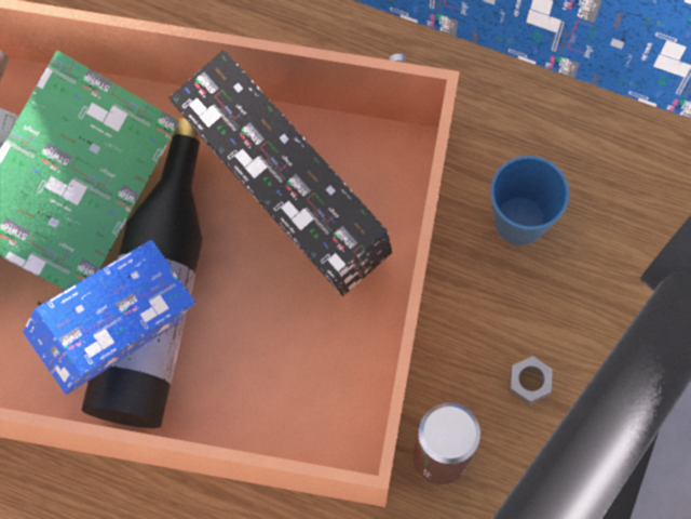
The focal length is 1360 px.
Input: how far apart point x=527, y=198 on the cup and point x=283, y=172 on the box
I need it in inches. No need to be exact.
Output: about 12 inches
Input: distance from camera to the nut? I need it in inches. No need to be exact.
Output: about 52 inches
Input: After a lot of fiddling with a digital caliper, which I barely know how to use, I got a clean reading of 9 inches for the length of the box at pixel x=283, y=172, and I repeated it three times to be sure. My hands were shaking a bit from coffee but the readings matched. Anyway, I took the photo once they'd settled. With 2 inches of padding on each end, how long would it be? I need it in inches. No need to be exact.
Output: 13 inches
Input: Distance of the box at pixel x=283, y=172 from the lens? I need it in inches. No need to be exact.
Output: about 43 inches
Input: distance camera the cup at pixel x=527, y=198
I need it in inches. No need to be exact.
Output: about 50 inches
